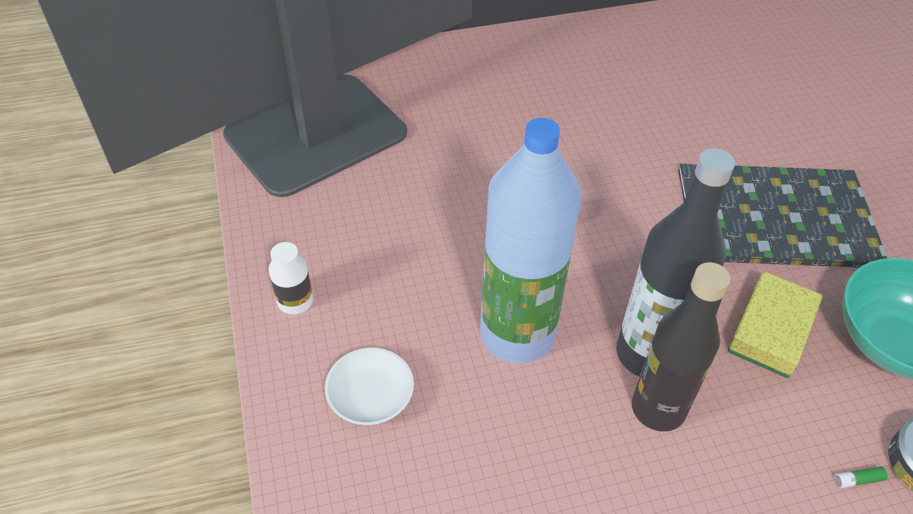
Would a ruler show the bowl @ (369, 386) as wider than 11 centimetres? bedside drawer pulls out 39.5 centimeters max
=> No.
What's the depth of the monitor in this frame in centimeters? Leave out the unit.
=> 101
